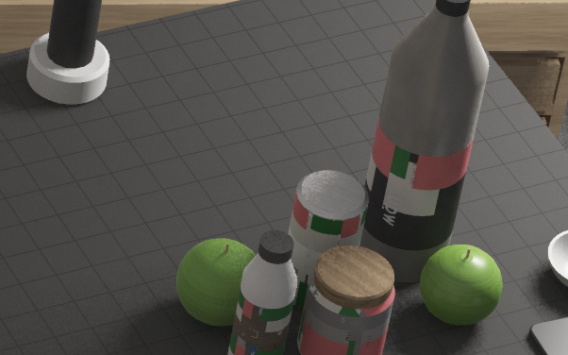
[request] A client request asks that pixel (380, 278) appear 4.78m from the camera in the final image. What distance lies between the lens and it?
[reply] 4.12m.
